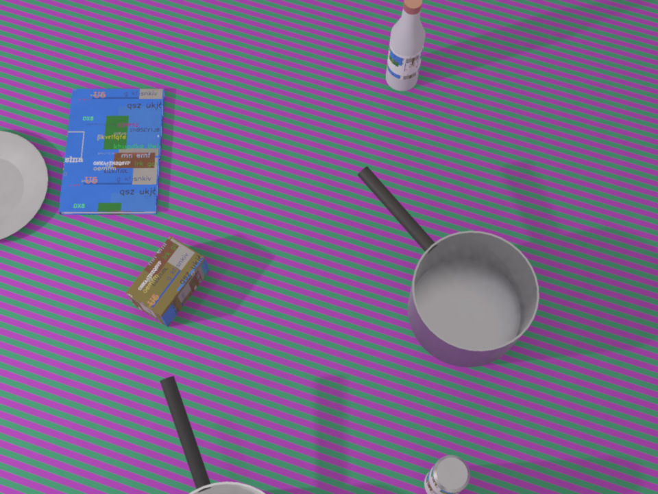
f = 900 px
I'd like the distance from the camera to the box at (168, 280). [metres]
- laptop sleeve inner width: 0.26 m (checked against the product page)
1.47 m
